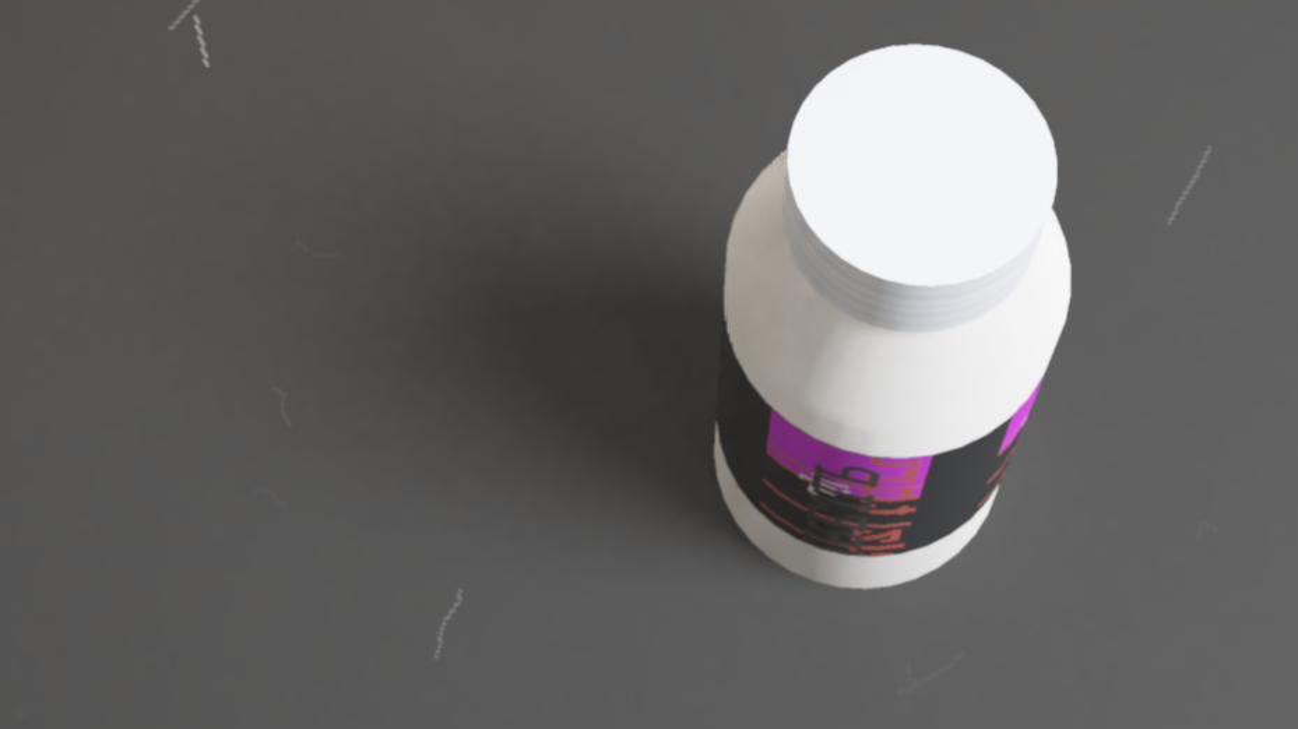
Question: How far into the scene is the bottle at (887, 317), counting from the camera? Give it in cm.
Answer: 25.6cm

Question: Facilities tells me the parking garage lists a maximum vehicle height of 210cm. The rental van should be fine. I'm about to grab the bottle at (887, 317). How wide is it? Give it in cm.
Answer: 4.1cm

